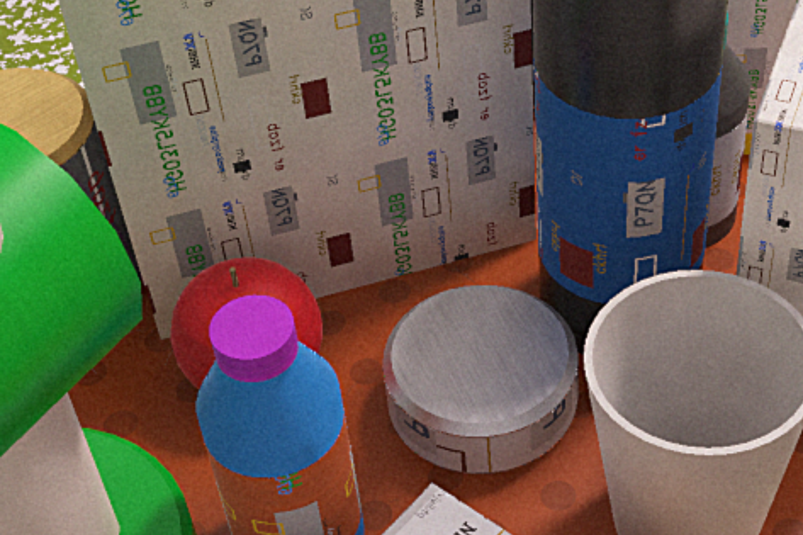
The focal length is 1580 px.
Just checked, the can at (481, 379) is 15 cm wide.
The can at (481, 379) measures 15 cm across.
